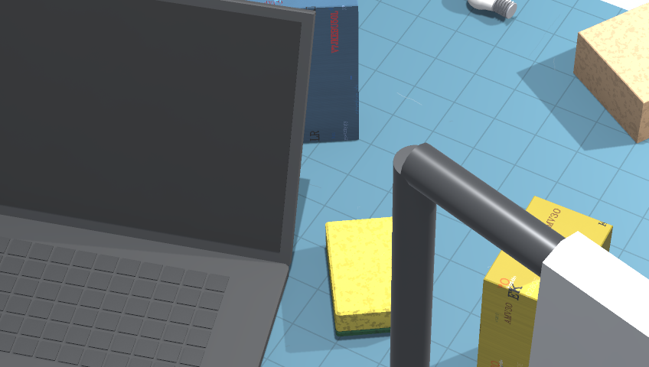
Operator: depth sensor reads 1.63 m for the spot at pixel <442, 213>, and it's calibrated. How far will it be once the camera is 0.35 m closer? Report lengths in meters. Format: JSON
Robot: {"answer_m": 1.28}
